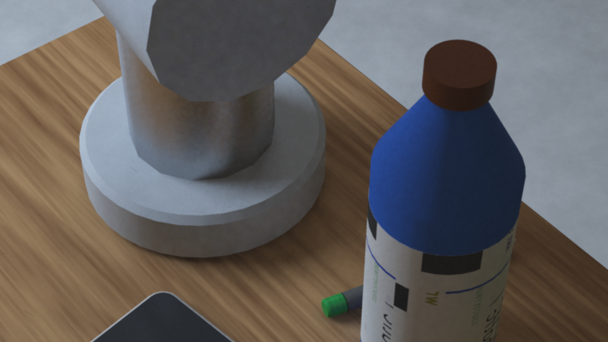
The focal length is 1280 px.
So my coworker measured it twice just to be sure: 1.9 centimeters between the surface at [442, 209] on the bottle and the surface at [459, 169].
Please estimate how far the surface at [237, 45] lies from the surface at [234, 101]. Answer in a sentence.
It comes to 5.8 centimeters.
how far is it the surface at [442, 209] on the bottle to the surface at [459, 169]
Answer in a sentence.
It's 1.9 centimeters.
